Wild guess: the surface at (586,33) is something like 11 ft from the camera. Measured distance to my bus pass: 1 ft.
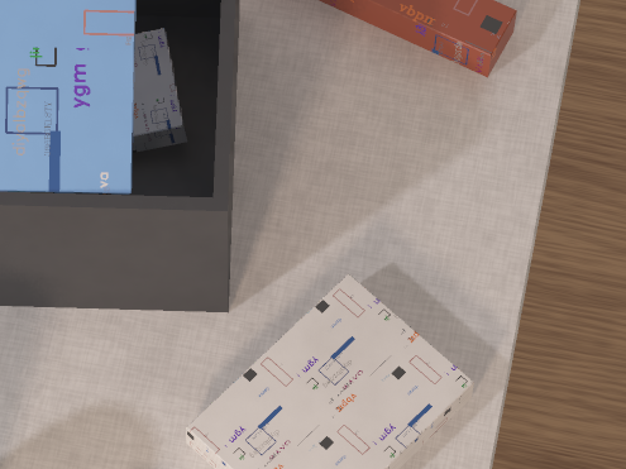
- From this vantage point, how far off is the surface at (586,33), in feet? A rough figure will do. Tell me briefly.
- 10 ft, roughly.
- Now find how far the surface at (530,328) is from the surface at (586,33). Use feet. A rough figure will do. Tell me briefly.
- Around 1 ft, point to point.
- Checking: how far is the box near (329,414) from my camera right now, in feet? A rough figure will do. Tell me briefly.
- 7 ft.
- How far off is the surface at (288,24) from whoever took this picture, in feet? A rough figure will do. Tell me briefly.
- 8 ft.
